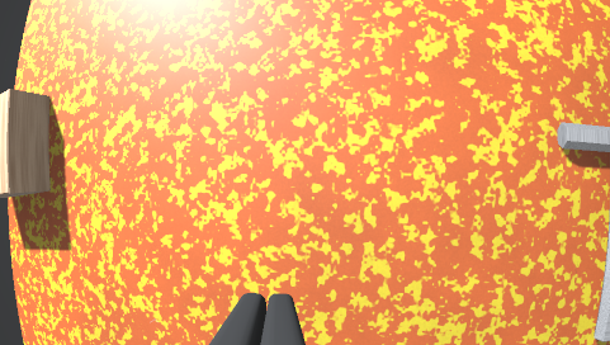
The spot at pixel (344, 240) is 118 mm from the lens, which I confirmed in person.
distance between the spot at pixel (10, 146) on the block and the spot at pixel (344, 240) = 149 mm.
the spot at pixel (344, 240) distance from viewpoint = 118 mm.
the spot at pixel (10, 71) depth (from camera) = 1334 mm.
